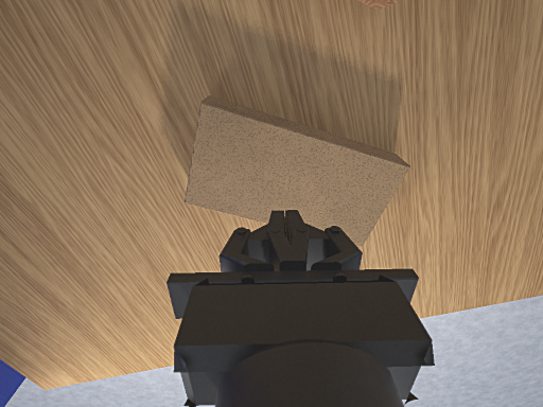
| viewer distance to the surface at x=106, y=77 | 0.18 m. |
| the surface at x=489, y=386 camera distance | 2.03 m. |
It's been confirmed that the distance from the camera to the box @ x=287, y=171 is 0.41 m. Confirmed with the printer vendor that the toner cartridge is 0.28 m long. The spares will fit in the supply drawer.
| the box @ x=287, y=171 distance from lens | 0.41 m. |
